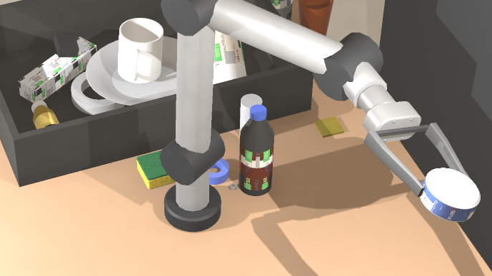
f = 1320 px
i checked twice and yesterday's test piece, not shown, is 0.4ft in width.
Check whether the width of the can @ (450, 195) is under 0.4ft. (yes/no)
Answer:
Yes.
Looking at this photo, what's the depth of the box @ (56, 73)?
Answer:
8.7ft.
